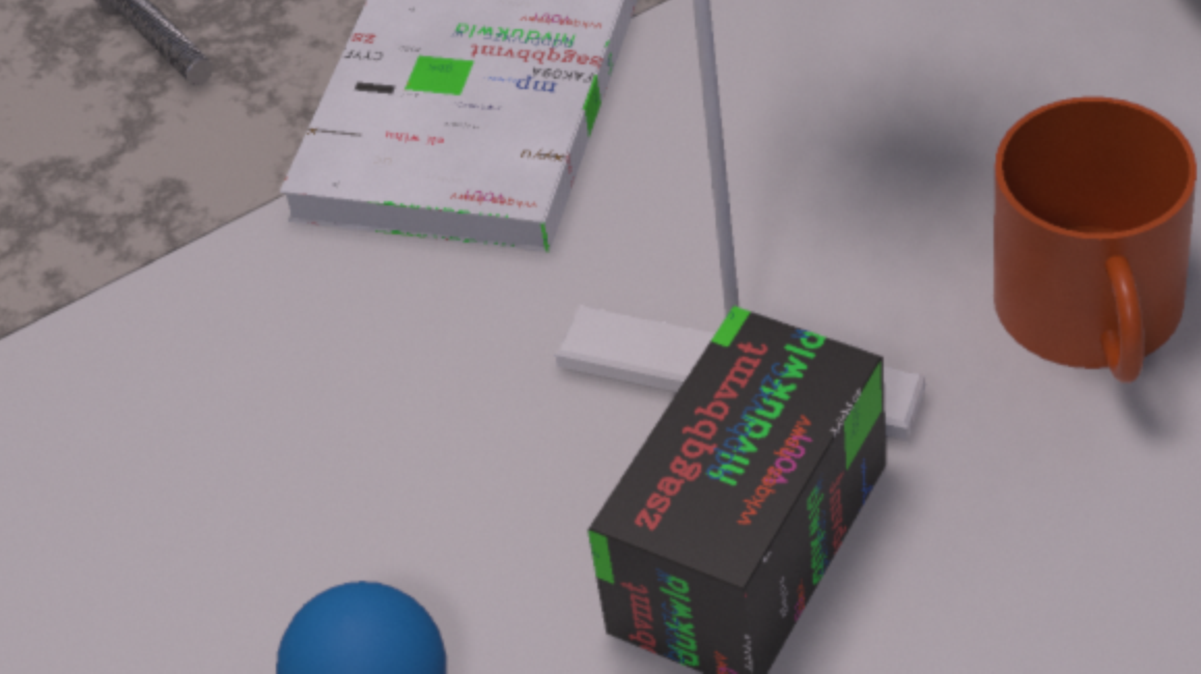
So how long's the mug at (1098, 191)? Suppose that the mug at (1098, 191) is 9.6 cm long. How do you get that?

Real size = 9.6 cm (your figure)
So the length is 9.6 cm.
